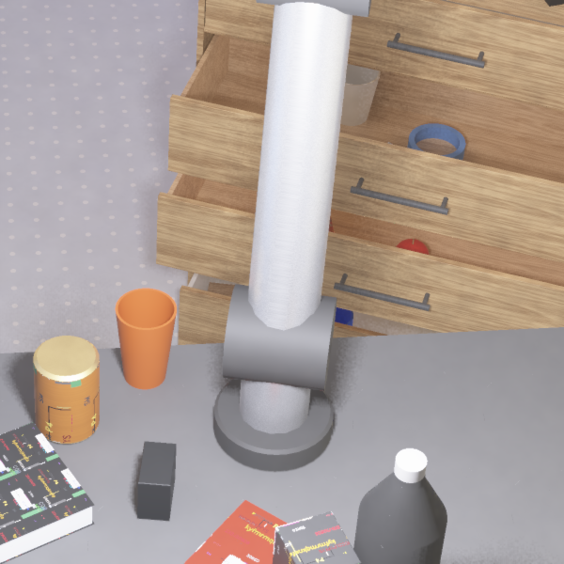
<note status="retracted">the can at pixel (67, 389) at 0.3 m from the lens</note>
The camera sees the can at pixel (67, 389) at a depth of 2.2 m.
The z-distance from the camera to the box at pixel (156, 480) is 2.2 m.
